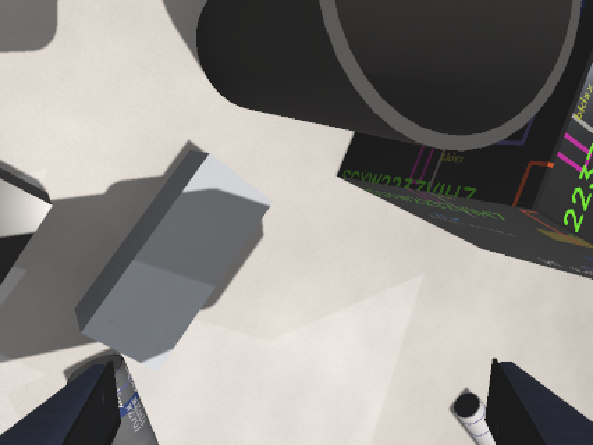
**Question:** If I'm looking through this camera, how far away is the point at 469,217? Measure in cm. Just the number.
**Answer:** 18.2

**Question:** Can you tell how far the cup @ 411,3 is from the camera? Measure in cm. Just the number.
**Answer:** 15.3

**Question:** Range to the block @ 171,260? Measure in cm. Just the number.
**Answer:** 16.8

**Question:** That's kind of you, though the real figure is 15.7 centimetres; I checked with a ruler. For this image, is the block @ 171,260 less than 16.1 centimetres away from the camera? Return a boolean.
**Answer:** true

